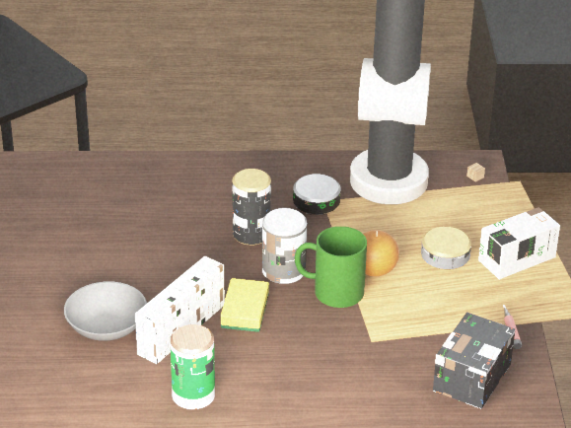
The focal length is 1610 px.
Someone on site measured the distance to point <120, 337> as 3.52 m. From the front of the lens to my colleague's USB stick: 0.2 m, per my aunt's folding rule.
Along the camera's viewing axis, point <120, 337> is 3.52 m out.
